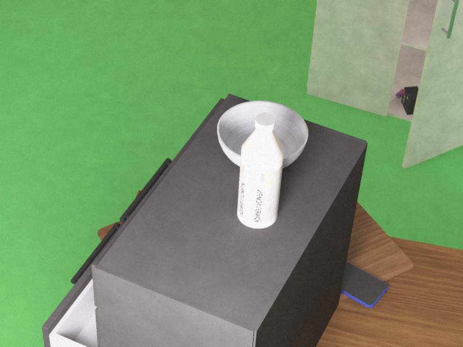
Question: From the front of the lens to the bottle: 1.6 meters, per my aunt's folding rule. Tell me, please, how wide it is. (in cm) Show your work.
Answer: Distance from the camera ≈ 160.0 cm (from the question)
Opposite edges: (239, 168), (281, 172)
Span in the image = √((281 - 239)² + (172 - 168)²) = 42 px
Focal length ≈ 1070 px
Physical span = distance from the camera × span in the image / focal length = 160.0 × 42 / 1070 = 6.3 cm
